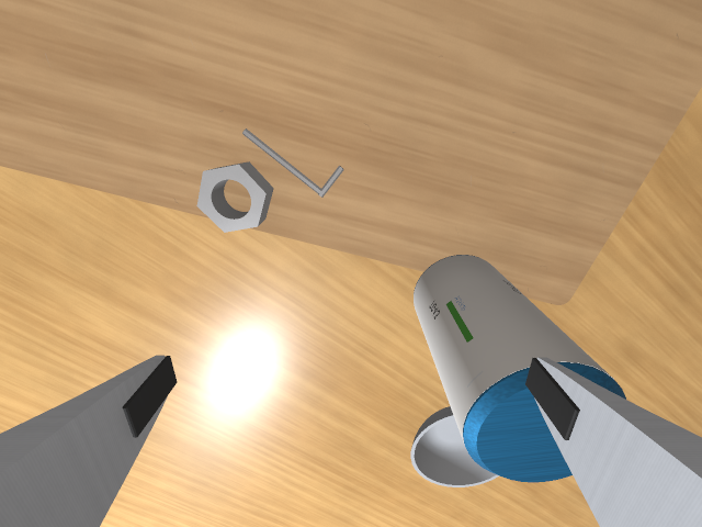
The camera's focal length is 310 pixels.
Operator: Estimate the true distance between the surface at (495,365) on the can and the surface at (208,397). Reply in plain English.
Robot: roughly 25.5 cm
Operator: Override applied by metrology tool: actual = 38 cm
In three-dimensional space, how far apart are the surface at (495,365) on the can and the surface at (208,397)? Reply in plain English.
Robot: Using the given value, 38 cm.
